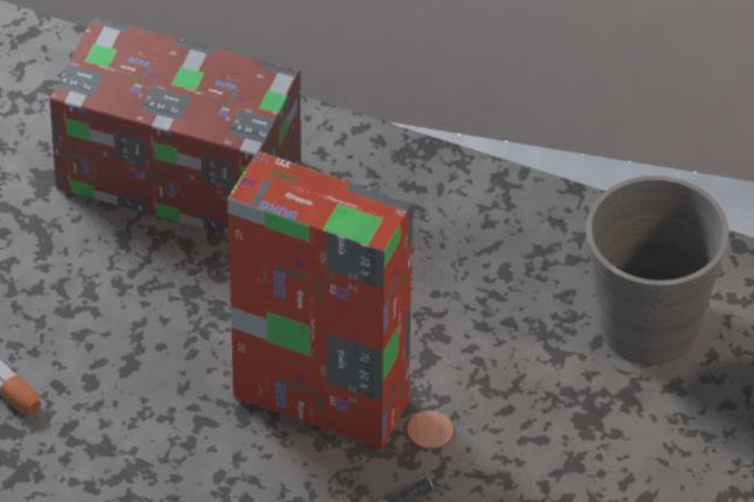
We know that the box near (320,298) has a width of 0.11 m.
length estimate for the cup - 0.12 m
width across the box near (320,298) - 0.11 m
